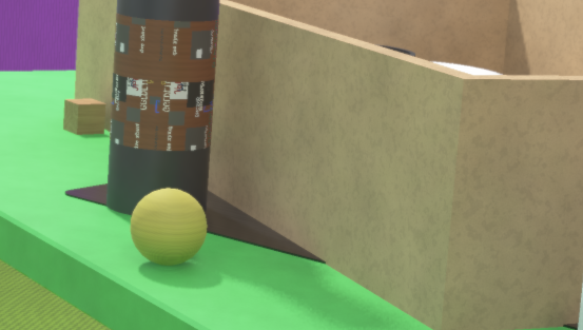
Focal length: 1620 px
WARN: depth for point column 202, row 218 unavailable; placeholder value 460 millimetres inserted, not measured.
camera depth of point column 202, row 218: 831 millimetres
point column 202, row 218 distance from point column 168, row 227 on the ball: 22 millimetres
